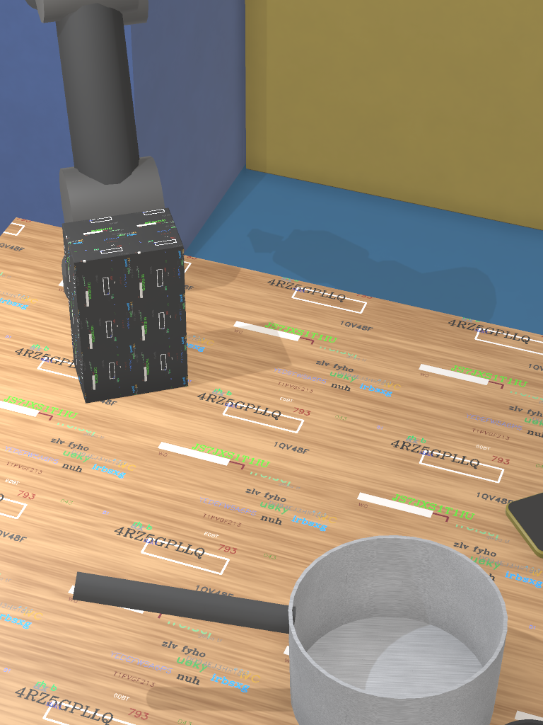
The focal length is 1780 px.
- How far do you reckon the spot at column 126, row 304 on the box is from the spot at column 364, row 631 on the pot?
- 0.39 m
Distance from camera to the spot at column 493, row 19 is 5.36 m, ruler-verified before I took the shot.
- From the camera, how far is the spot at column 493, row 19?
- 5.36 m
